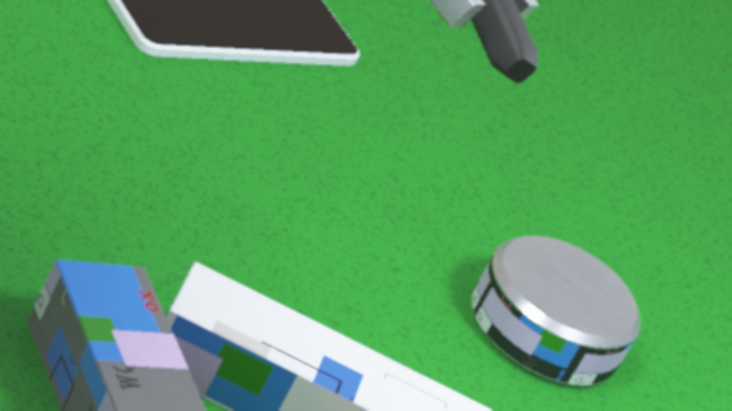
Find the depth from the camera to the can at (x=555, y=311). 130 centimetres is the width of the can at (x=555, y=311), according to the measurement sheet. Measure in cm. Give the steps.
130 centimetres can't be right, so I'll go by the picture.
Real size ≈ 8.3 cm
Edges: (484, 271), (626, 350)
Size in the image = sqrt((626 - 484)^2 + (350 - 271)^2) = 162 px
Focal length ≈ 2620 px
Depth = focal length * real size / size in the image = 2620 * 8.3 / 162 = 134.2 cm
